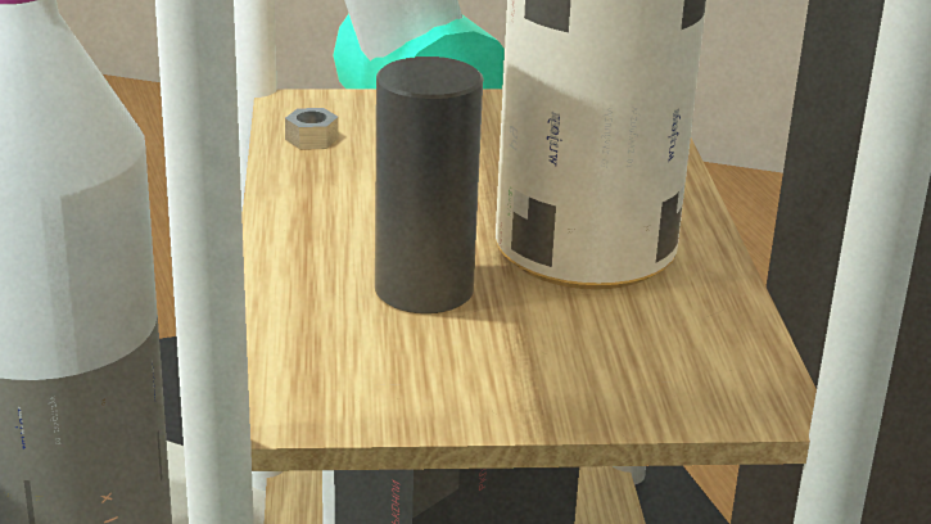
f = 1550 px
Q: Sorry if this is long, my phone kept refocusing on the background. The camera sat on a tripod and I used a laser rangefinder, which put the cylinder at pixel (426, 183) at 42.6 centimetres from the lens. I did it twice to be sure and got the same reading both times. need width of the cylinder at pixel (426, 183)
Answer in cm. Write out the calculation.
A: Depth = 42.6 cm, as given
Endpoints: (376, 184), (478, 185)
Apparent span = √((478 − 376)² + (185 − 184)²) = 102 px
True span = depth × apparent span / focal length = 42.6 × 102 / 1550 = 2.8 cm
